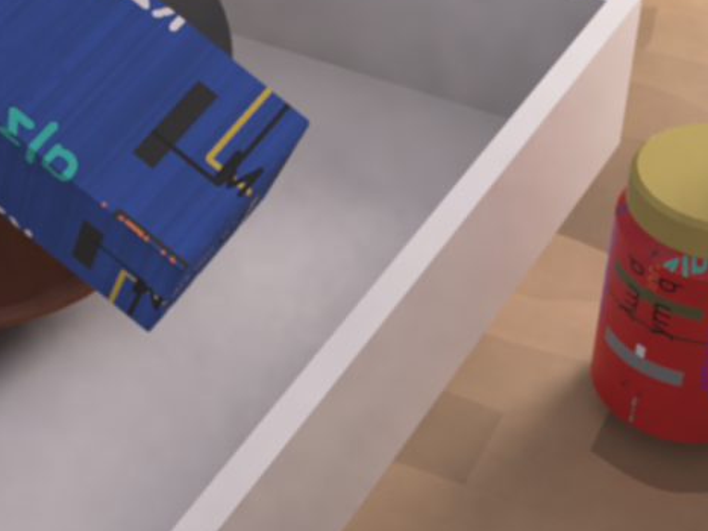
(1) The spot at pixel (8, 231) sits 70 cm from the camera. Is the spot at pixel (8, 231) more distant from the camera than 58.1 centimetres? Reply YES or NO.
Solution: YES
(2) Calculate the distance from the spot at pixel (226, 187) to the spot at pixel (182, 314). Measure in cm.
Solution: About 14.6 centimetres
